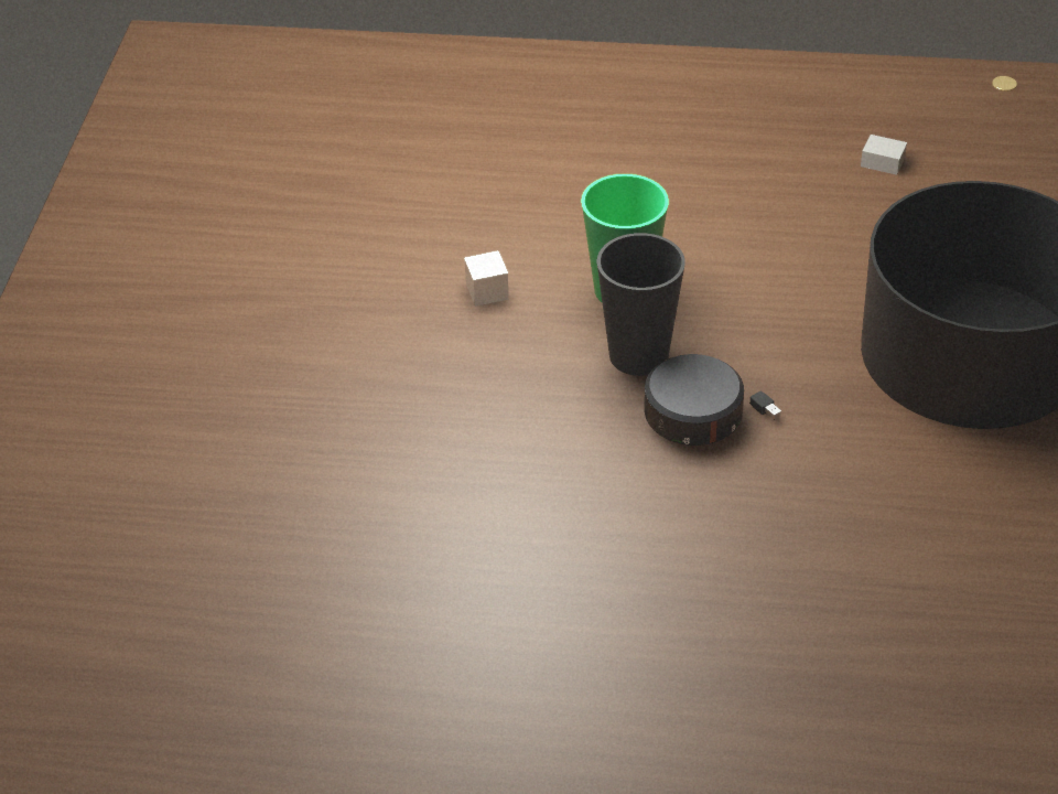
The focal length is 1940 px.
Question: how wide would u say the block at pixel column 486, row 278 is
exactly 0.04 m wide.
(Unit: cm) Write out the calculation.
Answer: Actual size ≈ 4.0 cm (your figure)
So the width is 4.0 cm.
